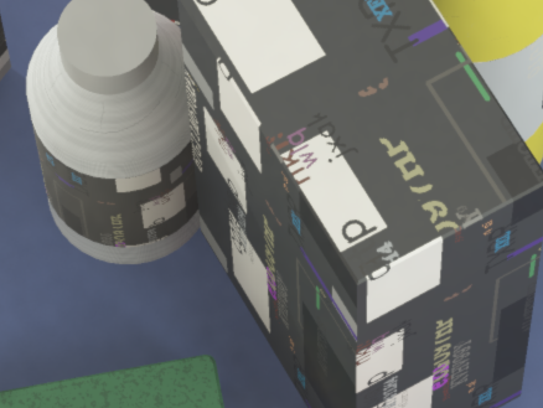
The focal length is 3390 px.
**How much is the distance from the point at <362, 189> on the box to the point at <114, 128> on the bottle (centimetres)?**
12.4 cm

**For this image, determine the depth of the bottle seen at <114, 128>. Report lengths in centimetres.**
103.1 cm

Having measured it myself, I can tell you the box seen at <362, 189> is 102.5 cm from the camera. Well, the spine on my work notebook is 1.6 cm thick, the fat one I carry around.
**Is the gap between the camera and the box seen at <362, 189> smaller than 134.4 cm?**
Yes

